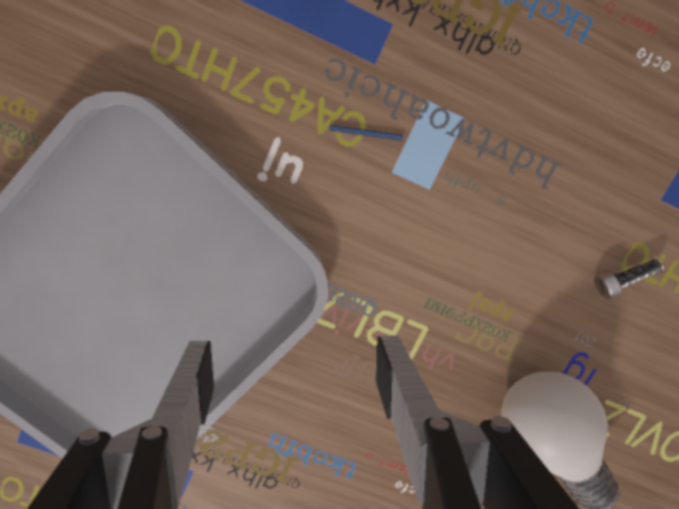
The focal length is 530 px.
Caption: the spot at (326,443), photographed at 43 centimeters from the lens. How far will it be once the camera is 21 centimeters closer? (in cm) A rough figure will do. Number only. 22
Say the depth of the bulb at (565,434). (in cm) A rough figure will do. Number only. 37
